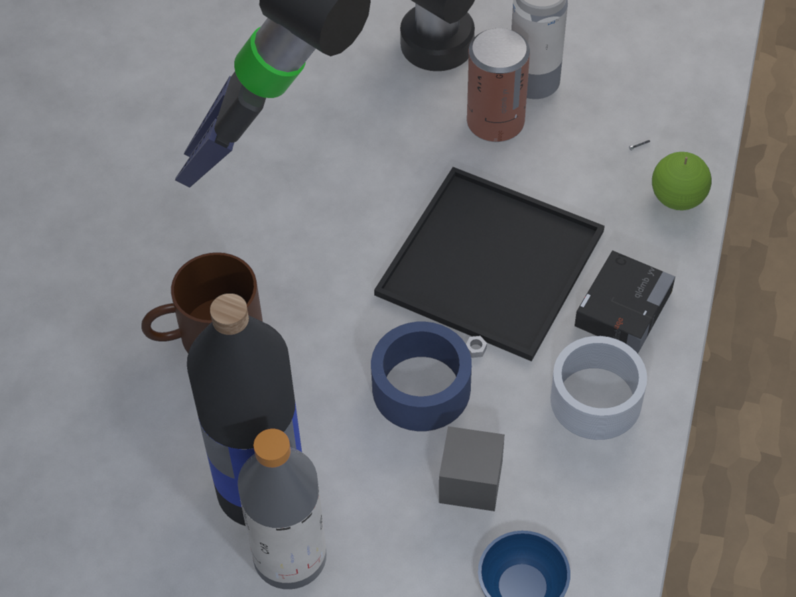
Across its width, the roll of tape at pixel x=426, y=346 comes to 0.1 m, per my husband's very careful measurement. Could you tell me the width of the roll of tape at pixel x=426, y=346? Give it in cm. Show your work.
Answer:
Real size = 10.0 cm (from the question)
No estimate is needed, so the answer is 10.0 cm.
